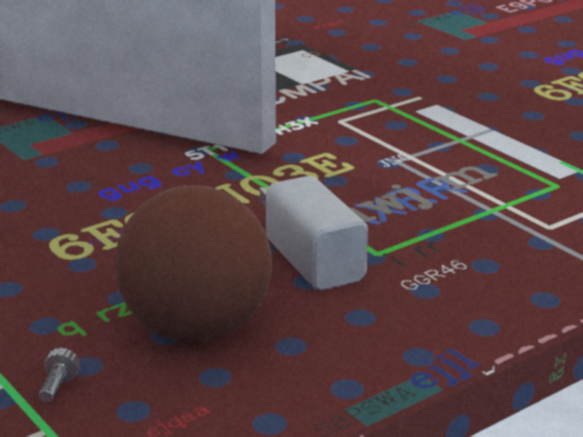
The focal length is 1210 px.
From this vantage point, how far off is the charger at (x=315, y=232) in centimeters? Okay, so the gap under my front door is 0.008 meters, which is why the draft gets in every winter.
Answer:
I'd estimate 46.6 cm.
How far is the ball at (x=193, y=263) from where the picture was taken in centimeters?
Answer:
I'd estimate 41.2 cm.
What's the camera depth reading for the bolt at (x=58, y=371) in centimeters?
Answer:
Depth: 41.5 cm.
